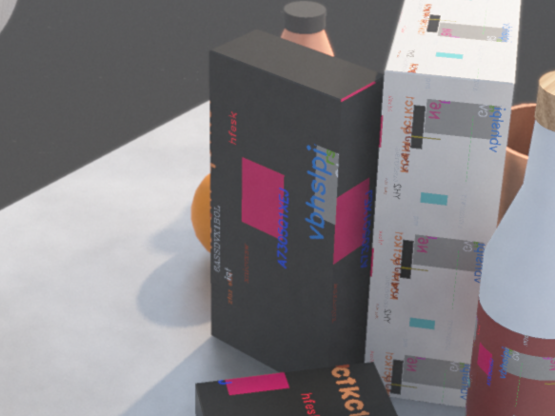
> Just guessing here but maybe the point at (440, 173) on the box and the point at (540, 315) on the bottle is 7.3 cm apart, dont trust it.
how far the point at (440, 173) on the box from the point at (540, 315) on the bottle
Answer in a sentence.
The distance from the point at (440, 173) on the box to the point at (540, 315) on the bottle is 10 cm.
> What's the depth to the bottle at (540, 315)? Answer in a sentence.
Measured from the camera, the bottle at (540, 315) is 58.9 cm away.
